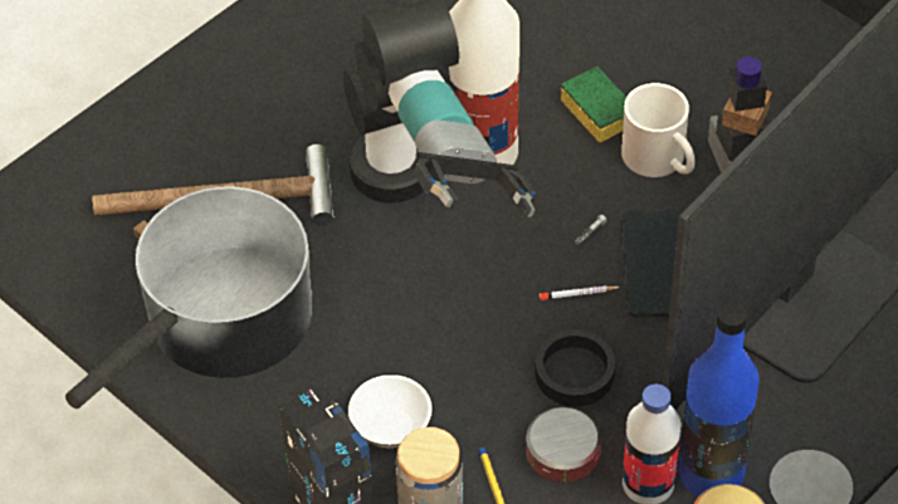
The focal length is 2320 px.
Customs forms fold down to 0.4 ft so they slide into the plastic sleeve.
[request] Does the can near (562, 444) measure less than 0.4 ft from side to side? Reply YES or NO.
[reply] YES
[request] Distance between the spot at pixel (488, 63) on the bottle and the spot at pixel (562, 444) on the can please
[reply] ~1.5 ft
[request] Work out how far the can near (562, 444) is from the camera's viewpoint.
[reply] ~8.6 ft
